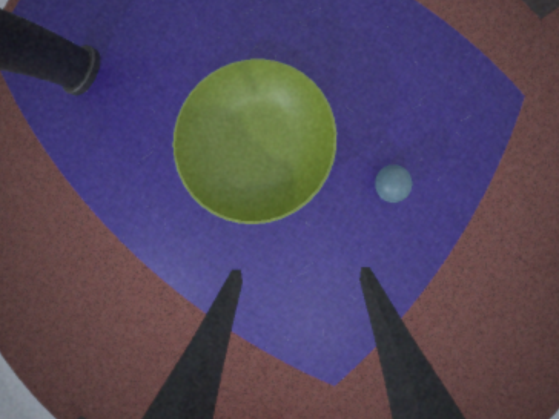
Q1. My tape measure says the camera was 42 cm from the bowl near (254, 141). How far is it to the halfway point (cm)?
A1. 21 centimetres.

